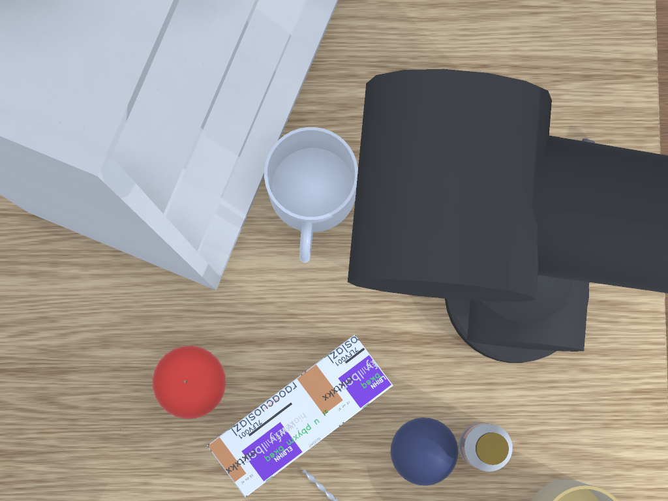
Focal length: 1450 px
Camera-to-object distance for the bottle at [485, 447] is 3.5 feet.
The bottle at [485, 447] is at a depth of 3.5 feet.
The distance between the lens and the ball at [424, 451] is 3.6 feet.
